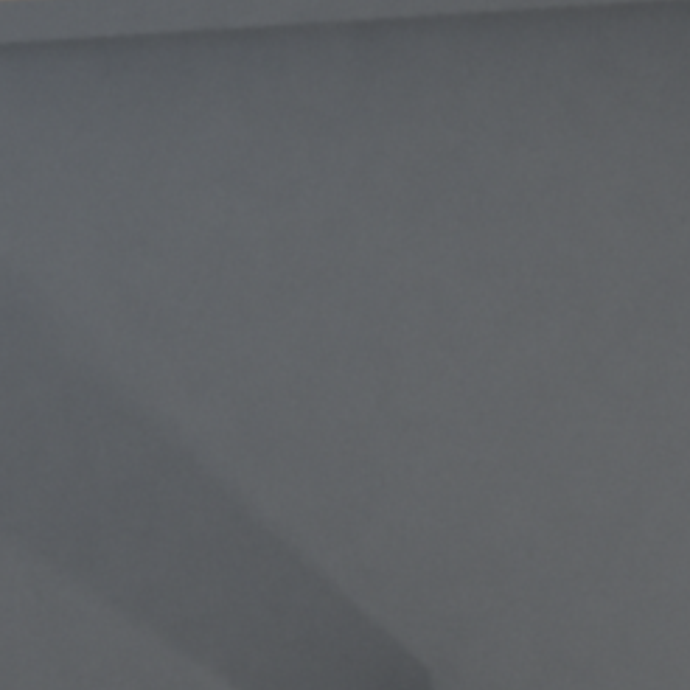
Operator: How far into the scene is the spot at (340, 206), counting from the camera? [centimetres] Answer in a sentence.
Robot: It's roughly 9.5 centimeters from the lens.
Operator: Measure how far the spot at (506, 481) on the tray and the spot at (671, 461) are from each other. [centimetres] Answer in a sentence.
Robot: They're about 1.8 centimeters apart.
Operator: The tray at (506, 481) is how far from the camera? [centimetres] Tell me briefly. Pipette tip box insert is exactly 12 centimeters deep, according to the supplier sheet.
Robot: Close to 10.4 centimeters.
